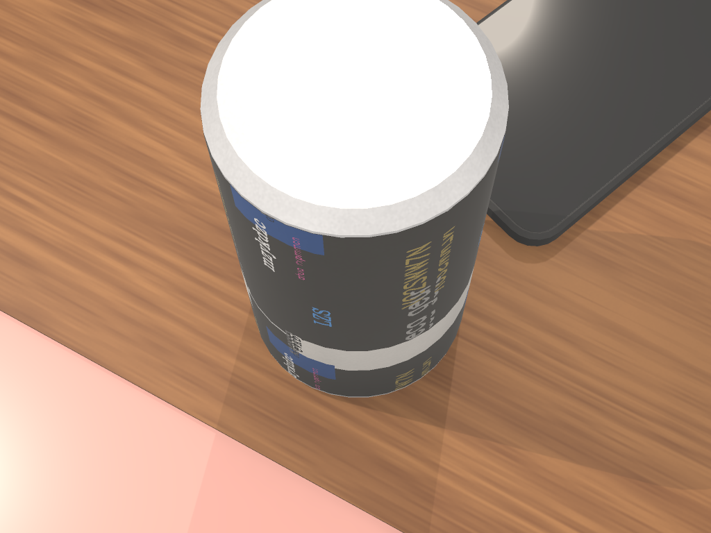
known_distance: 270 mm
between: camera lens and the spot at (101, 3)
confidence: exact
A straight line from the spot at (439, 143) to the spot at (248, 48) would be 33 mm long.
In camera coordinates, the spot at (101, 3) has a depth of 270 mm.
